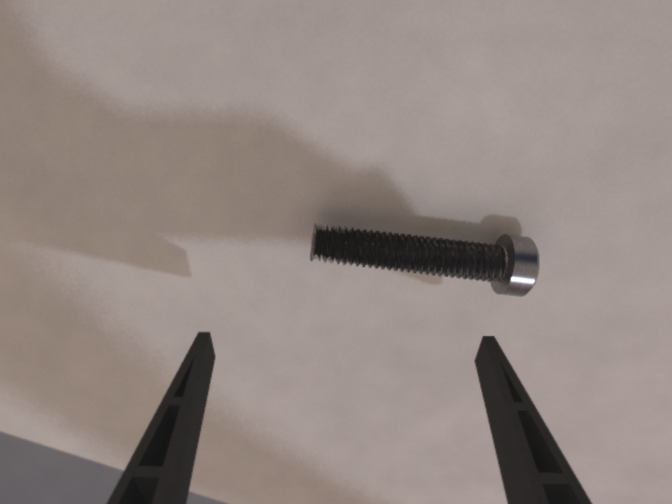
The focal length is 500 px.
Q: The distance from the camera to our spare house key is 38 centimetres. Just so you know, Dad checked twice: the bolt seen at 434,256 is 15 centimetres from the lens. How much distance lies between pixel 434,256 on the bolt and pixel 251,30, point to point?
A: 8 centimetres
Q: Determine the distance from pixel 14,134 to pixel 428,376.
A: 17 centimetres
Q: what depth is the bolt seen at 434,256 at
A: 15 centimetres
